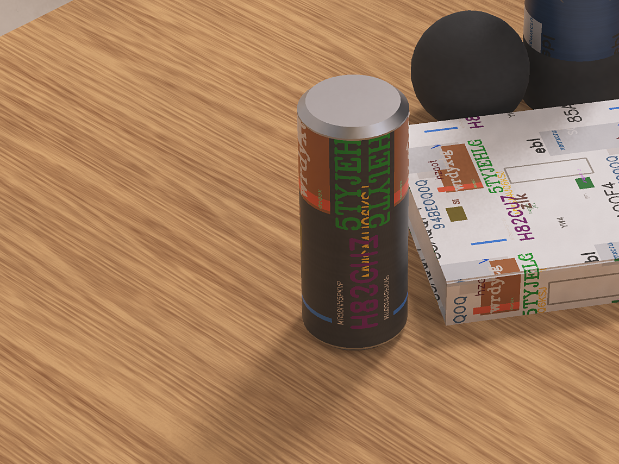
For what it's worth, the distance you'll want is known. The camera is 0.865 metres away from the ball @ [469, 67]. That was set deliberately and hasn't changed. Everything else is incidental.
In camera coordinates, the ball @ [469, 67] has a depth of 0.865 metres.
